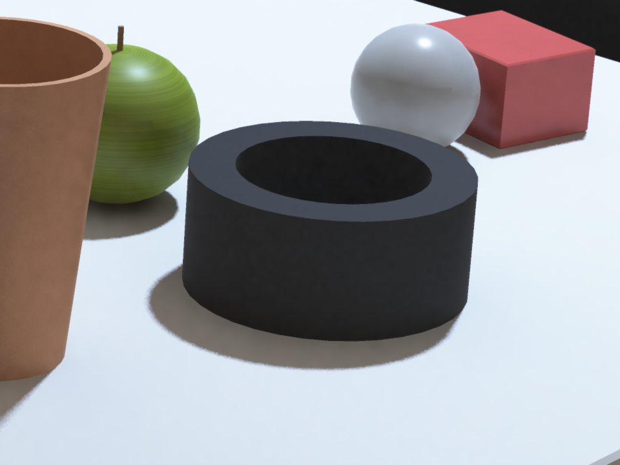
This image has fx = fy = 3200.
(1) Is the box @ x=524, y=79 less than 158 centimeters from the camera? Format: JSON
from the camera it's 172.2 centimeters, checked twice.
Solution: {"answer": false}
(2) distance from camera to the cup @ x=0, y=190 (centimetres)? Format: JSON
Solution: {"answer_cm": 135.6}
